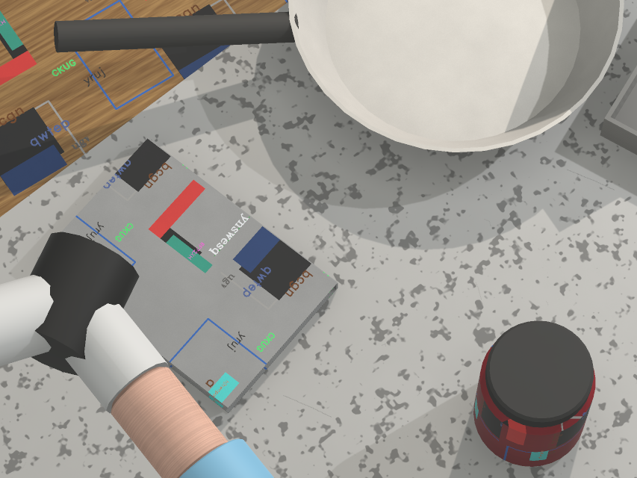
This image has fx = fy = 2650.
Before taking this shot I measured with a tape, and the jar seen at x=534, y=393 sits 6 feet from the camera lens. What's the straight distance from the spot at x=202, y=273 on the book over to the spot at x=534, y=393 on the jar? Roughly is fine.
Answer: 1 foot
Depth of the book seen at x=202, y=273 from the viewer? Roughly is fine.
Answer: 6 feet
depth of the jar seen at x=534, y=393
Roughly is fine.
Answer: 6 feet
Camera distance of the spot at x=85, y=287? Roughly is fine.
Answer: 6 feet
